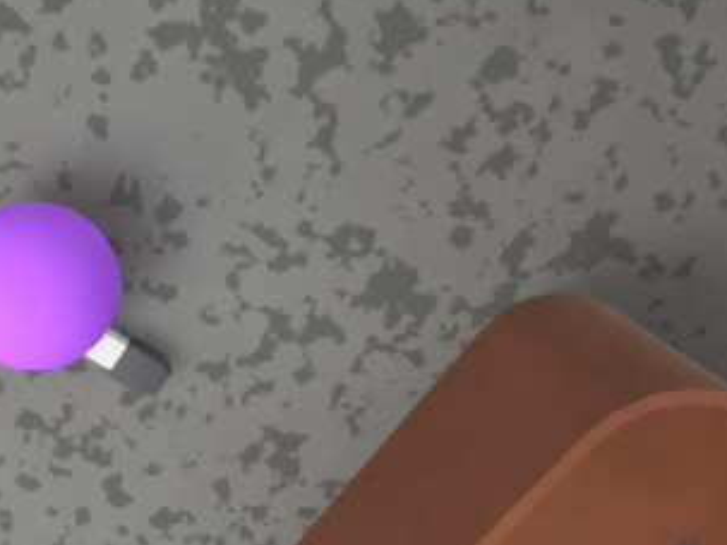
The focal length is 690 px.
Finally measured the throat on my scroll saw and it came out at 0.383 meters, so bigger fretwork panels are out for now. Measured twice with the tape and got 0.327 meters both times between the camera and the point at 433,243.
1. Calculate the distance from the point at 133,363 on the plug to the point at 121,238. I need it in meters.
0.058
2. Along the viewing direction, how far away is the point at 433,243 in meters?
0.327
